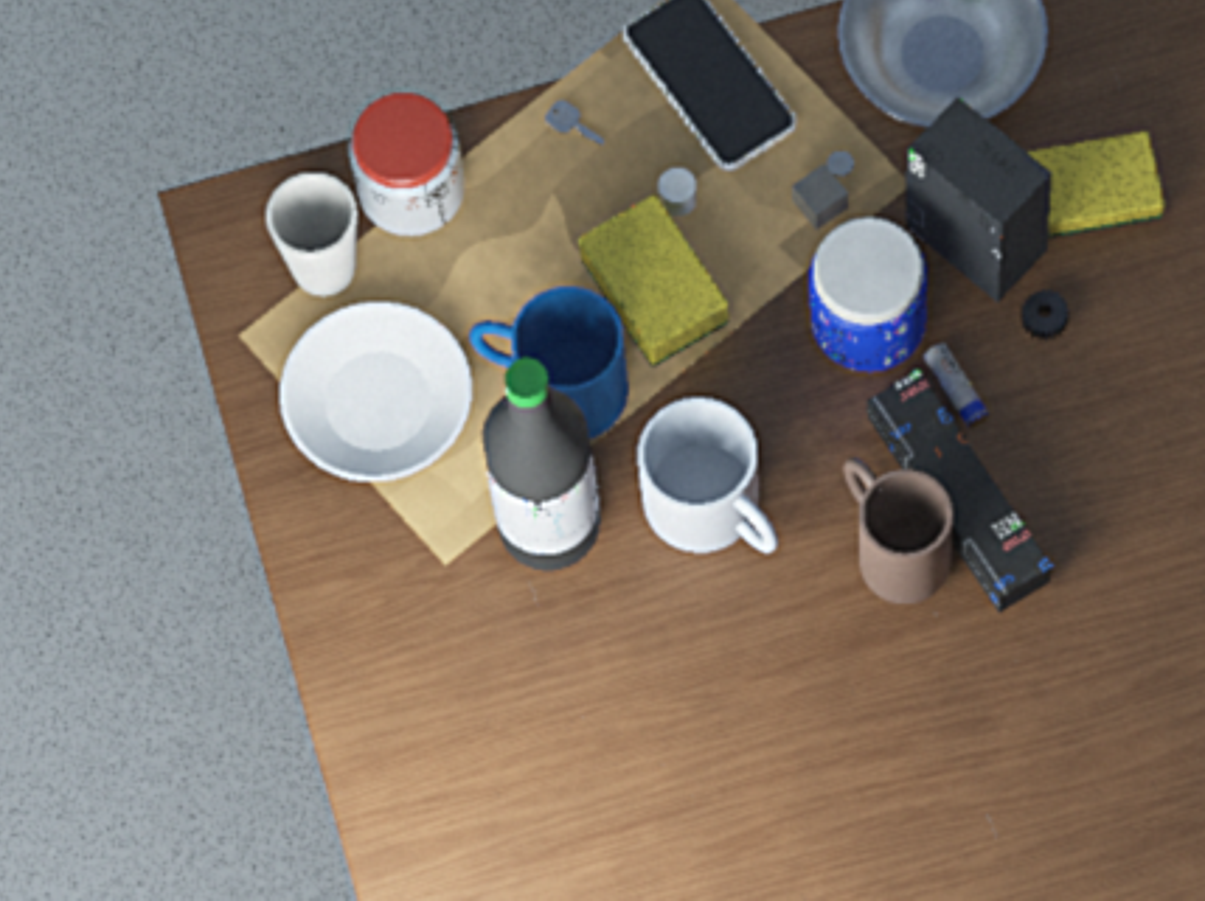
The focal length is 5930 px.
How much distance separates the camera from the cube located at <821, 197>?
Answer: roughly 14.6 feet
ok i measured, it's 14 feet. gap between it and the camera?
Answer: 14 feet
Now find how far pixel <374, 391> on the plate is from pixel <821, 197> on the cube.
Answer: roughly 1.1 feet
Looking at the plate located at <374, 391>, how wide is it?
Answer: roughly 0.4 feet
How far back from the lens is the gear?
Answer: roughly 13.9 feet
